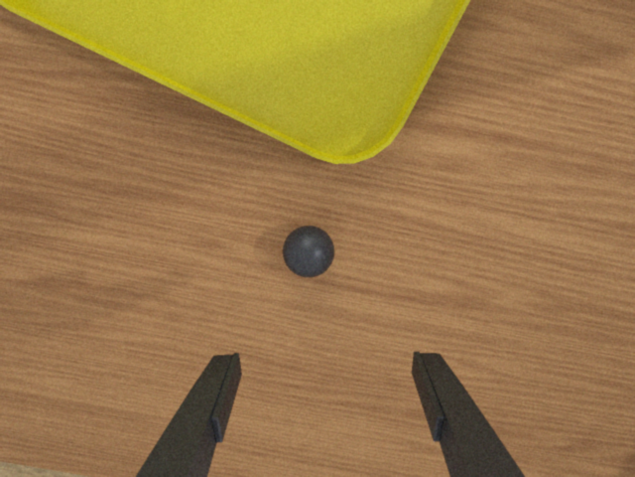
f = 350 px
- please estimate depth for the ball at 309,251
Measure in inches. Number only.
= 9.6
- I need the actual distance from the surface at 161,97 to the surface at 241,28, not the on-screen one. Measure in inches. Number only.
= 2.9
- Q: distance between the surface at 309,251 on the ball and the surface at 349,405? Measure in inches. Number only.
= 7.4
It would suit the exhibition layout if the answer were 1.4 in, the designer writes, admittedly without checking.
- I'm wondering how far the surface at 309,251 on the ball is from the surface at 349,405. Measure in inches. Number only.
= 7.4
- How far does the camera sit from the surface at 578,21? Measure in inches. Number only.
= 8.7
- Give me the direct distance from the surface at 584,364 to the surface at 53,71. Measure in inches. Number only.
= 19.3
